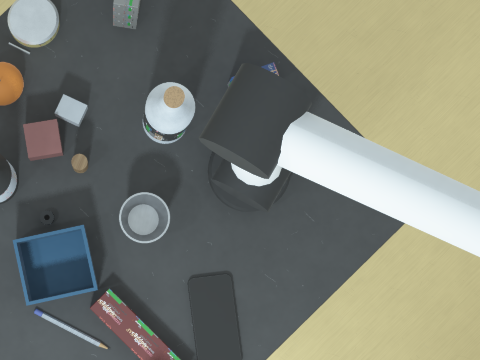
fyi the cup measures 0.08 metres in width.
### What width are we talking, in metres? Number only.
0.08

